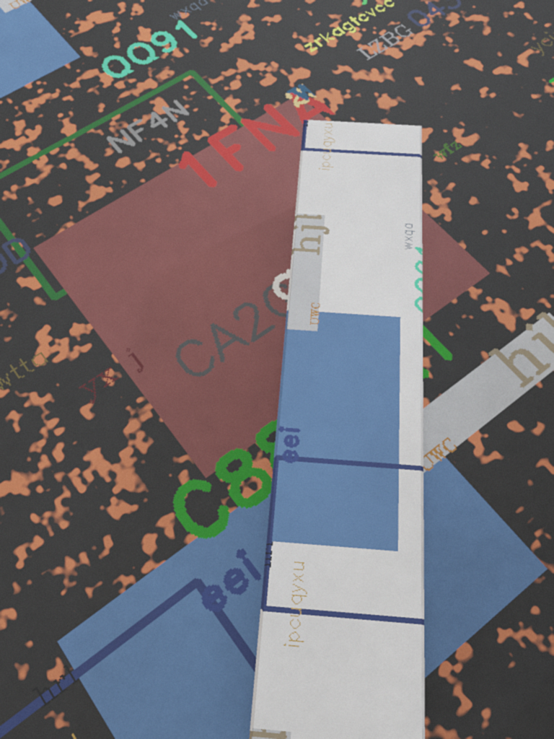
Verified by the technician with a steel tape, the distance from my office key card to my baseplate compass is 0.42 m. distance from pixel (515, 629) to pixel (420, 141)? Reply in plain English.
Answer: My estimate is 0.164 m.
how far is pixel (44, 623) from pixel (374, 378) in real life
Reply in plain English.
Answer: Roughly 0.129 m in a straight line.
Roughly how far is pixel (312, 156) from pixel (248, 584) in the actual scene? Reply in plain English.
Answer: Close to 0.145 m.
